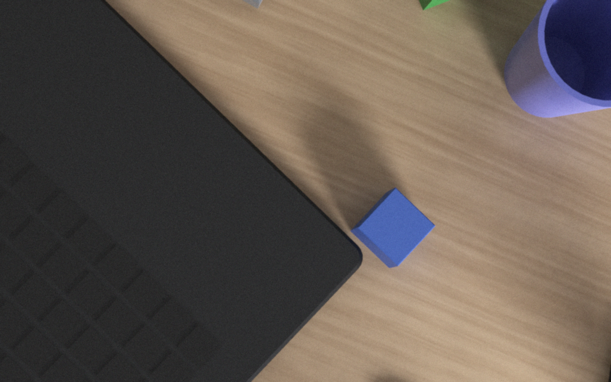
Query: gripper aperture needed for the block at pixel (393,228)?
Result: Roughly 0.029 meters.
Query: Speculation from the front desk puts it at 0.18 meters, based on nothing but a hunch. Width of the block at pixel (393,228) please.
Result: Roughly 0.029 meters.
